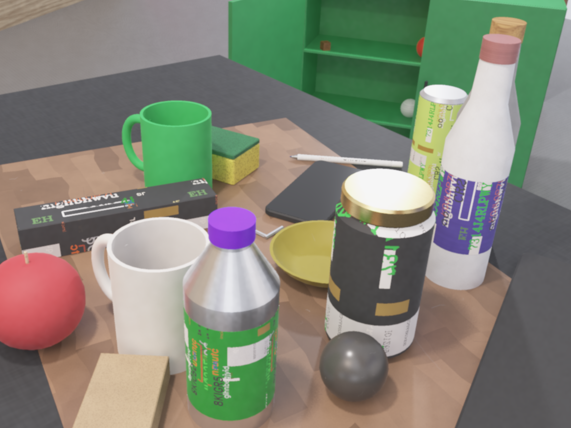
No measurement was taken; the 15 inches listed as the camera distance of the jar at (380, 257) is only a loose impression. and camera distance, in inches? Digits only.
18.8
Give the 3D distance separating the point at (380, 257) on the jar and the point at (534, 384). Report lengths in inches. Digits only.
6.2
